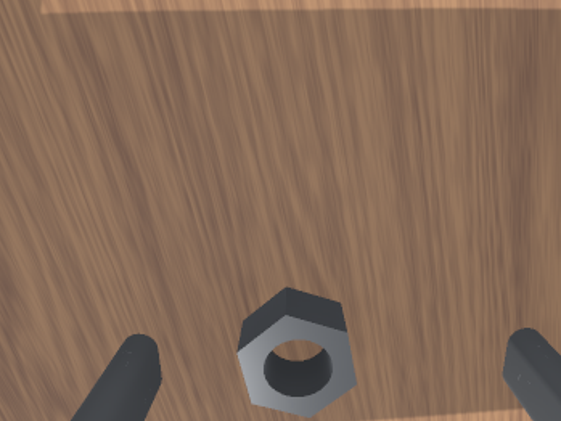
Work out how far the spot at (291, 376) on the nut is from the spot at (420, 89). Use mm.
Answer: Approximately 95mm.
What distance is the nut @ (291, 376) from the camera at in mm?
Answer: Approximately 135mm.
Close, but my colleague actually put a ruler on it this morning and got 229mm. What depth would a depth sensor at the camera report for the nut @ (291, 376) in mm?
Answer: 229mm.
